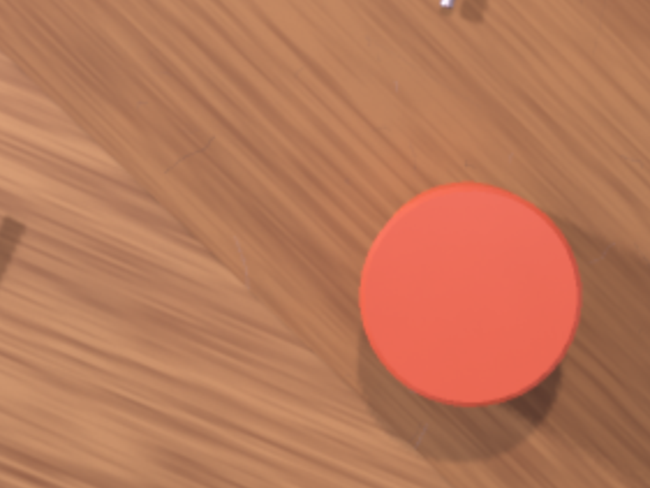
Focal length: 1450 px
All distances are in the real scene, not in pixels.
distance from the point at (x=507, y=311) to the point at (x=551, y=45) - 87 mm
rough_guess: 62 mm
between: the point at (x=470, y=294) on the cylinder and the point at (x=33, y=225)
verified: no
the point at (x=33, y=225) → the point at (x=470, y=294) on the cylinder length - 130 mm
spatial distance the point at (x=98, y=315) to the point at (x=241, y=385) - 42 mm
